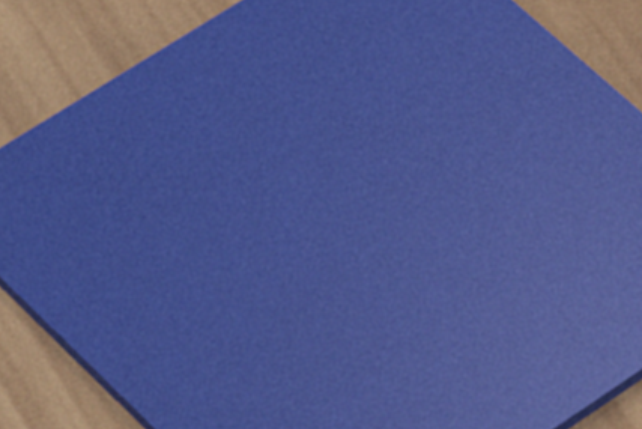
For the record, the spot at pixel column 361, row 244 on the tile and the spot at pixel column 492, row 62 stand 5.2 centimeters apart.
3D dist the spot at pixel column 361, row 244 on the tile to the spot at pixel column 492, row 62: 5.2 centimeters
